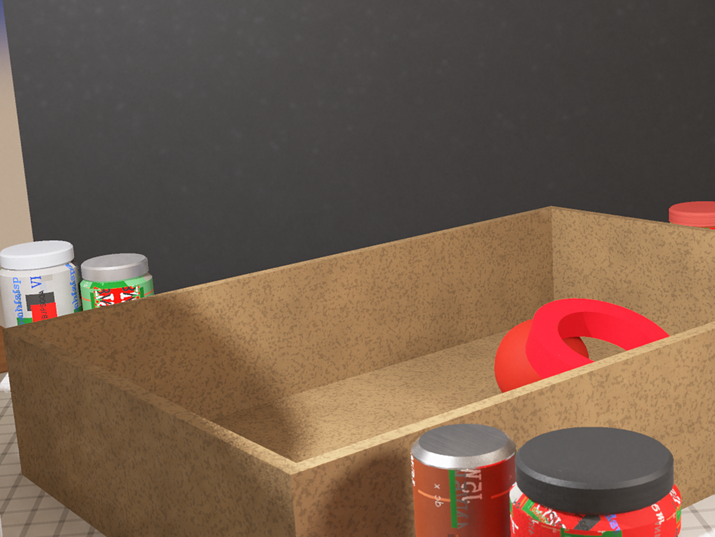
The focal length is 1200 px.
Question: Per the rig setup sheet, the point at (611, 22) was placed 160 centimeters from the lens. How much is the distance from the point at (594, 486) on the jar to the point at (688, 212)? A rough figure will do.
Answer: 81 centimeters

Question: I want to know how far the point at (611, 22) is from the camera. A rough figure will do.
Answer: 160 centimeters

